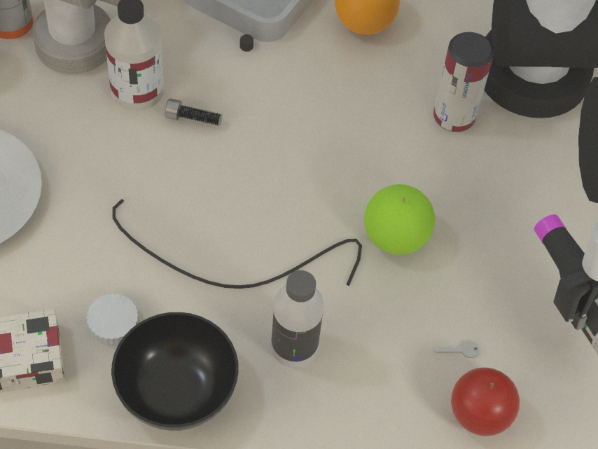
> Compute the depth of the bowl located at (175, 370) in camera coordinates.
1.4 m.
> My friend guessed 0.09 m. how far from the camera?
1.4 m.
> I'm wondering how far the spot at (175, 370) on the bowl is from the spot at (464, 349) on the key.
0.32 m.
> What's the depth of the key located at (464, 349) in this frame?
1.44 m.
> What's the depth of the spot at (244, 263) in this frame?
1.49 m.
